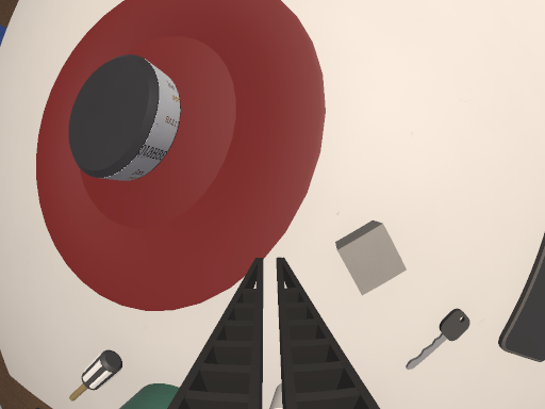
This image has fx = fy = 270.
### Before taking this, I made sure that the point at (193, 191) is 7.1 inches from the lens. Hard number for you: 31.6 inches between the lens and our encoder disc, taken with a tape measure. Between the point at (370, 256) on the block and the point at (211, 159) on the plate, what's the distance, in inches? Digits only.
4.6

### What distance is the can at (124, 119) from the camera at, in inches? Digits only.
5.9

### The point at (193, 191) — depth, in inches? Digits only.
7.1

